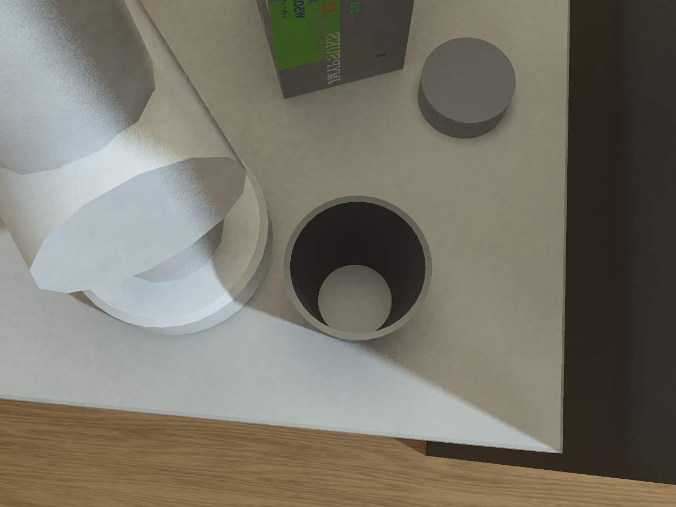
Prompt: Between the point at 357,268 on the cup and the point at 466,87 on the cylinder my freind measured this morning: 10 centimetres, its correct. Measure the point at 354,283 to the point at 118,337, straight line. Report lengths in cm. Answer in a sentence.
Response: I get 11.1 centimetres.

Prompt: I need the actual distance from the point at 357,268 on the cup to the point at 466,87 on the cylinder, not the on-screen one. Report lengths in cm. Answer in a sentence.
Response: That's given as 10 centimetres.

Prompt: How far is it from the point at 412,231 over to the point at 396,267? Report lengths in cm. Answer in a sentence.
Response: It comes to 4 centimetres.

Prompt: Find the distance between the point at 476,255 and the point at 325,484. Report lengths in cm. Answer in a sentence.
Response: I get 74.1 centimetres.

